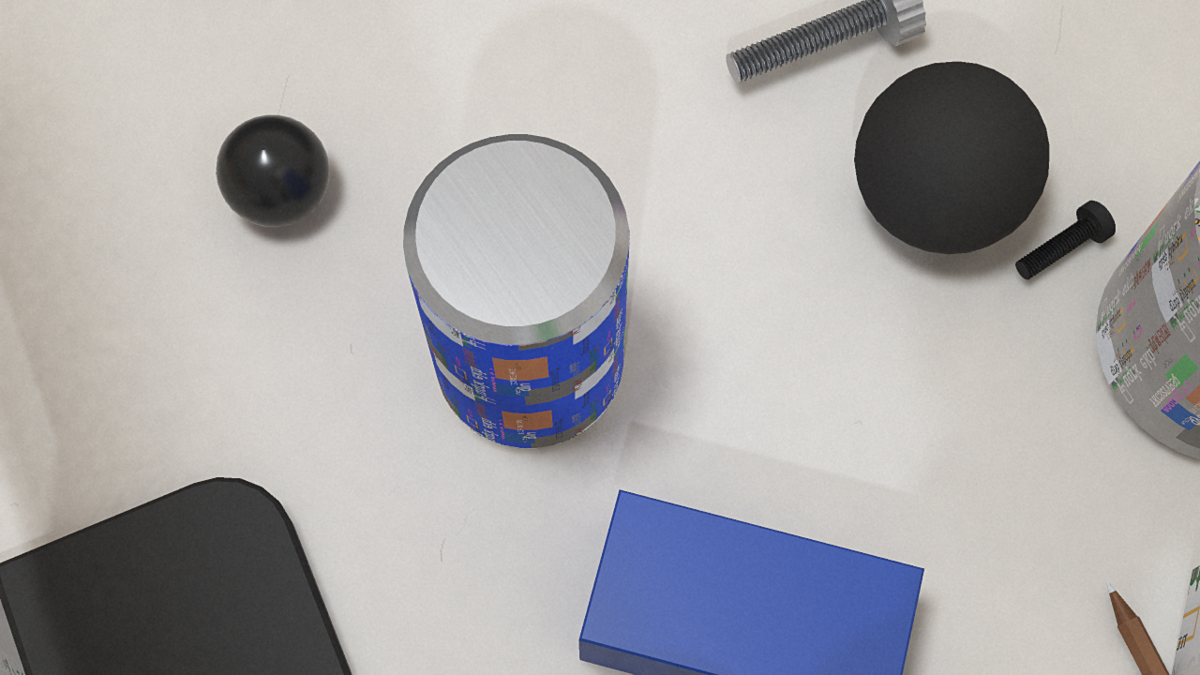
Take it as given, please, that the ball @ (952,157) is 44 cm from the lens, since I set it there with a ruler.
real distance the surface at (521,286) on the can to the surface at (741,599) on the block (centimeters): 10
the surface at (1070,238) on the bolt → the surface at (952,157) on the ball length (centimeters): 5
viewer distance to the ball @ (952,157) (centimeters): 44
